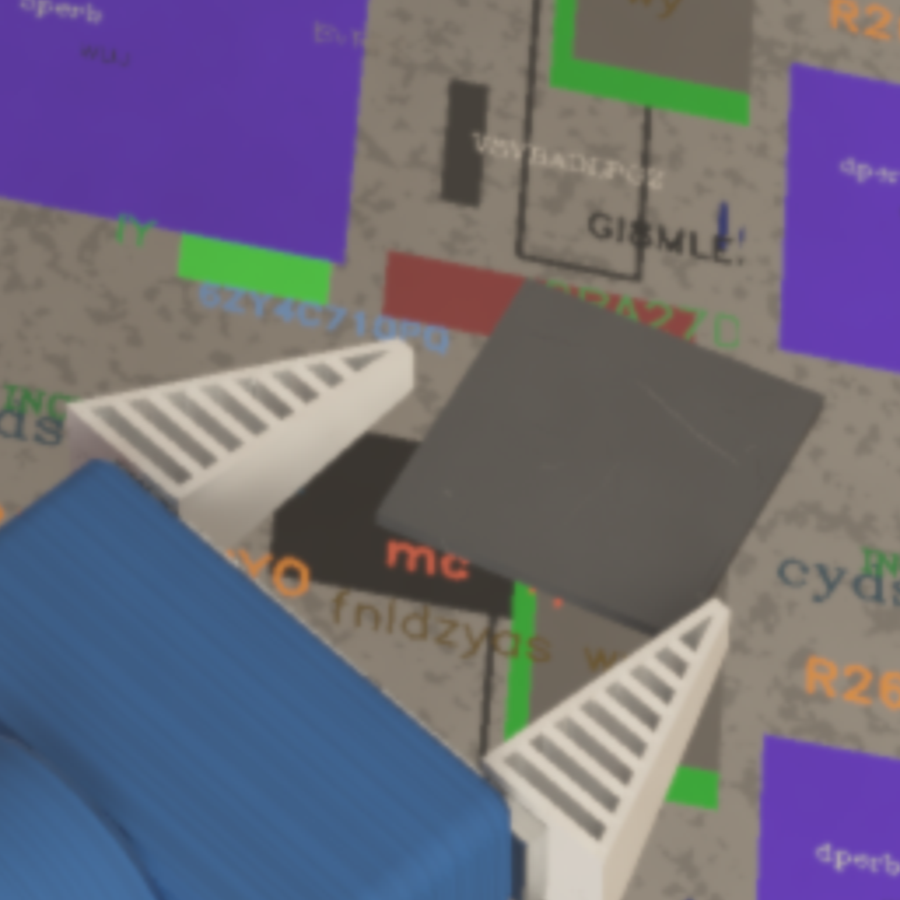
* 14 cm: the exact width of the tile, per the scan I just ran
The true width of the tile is 14 cm.
